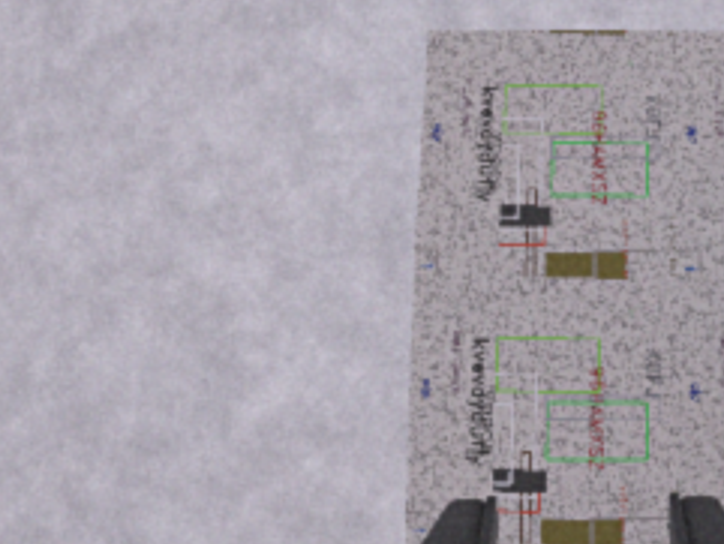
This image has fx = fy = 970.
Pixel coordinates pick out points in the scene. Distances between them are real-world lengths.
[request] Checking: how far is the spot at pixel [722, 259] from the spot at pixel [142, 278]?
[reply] 1.038 metres
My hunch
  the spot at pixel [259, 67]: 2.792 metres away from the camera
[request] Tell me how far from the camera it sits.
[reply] 1.464 metres
